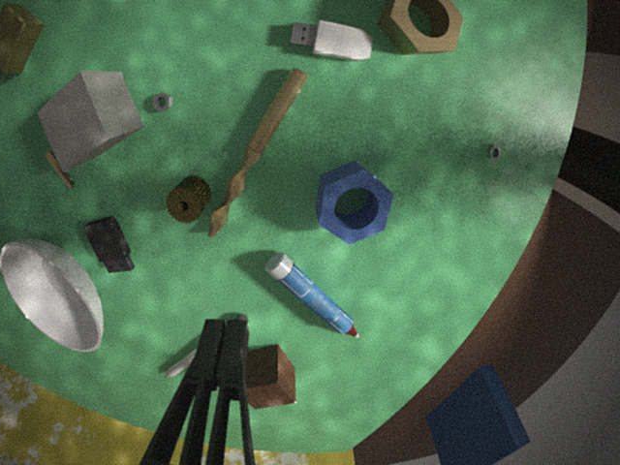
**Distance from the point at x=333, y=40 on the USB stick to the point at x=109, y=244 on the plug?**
Approximately 0.188 m.

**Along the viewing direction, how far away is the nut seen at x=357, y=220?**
About 0.16 m.

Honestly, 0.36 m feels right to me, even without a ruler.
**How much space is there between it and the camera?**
Roughly 0.16 m from the viewpoint.

